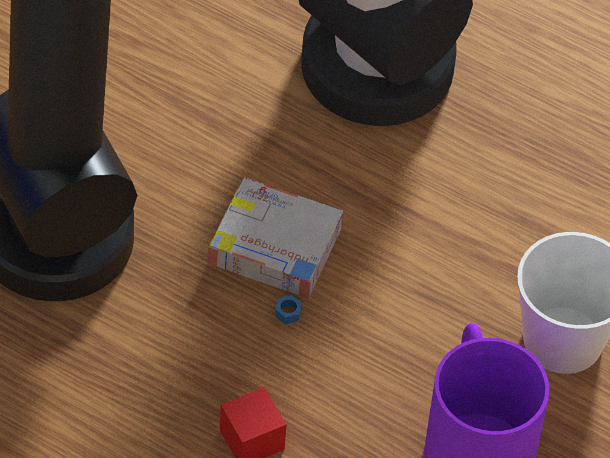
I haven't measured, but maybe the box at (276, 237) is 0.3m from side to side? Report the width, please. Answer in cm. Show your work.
Depth ~ 244.6 cm
Edge pixels: (223, 218), (328, 255)
Apparent size = sqrt((328 - 223)**2 + (255 - 218)**2) = 111 px
Focal length ~ 3050 px
Real size = depth * apparent size / focal length = 244.6 * 111 / 3050 = 8.9 cm
